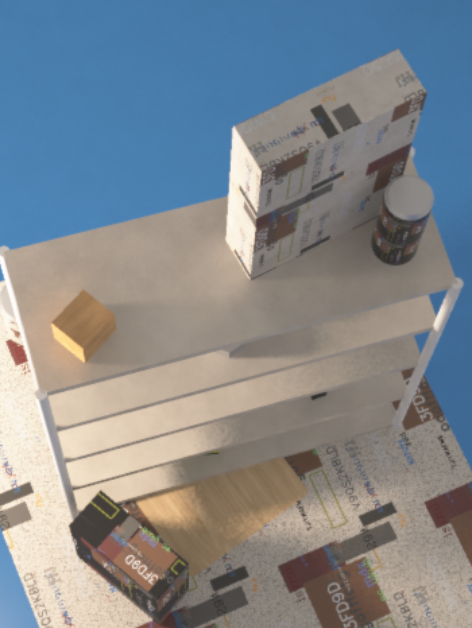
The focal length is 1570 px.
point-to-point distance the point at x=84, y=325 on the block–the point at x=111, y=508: 0.43 m
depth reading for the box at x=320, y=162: 1.55 m
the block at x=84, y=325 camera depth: 1.68 m
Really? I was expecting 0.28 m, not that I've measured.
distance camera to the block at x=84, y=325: 1.68 m
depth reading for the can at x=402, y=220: 1.65 m
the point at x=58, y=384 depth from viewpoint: 1.71 m
